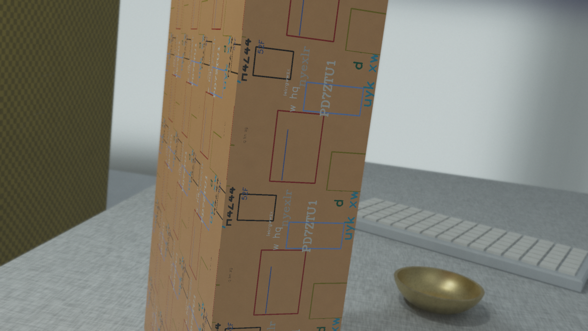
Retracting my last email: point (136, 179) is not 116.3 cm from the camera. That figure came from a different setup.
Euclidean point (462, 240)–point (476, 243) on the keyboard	1.6 cm
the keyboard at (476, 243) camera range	69.2 cm
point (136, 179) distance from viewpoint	480.8 cm
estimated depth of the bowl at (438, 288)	56 cm
